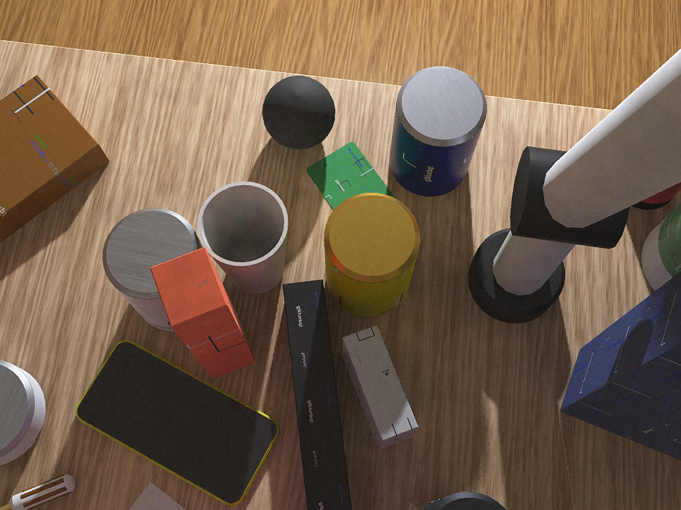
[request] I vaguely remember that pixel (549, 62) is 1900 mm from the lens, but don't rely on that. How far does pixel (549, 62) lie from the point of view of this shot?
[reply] Approximately 1610 mm.
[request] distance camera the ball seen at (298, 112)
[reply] Approximately 702 mm.
